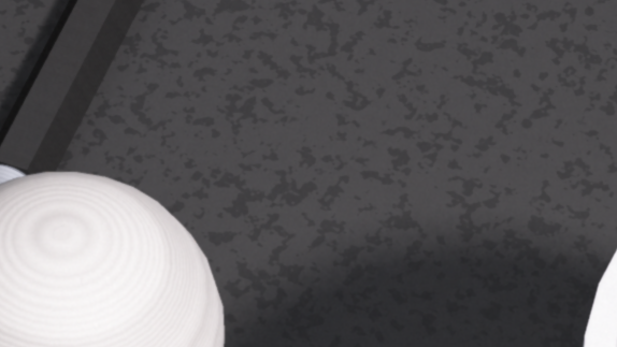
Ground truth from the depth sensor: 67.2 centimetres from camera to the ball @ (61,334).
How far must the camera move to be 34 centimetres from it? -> That would be 33.2 centimetres.
